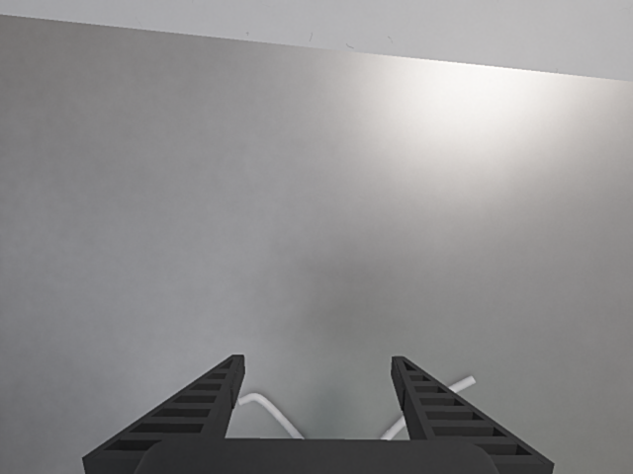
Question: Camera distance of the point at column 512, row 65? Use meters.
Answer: 0.233m or so.

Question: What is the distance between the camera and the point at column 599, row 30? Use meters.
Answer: Maybe 0.229m.

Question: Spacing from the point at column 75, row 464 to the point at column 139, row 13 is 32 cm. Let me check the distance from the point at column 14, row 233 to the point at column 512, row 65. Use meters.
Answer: It comes to 0.354m.

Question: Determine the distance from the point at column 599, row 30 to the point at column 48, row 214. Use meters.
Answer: 0.38m

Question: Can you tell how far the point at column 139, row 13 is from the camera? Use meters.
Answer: The camera is 0.244m from the point at column 139, row 13.

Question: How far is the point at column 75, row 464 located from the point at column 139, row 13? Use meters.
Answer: 0.32m

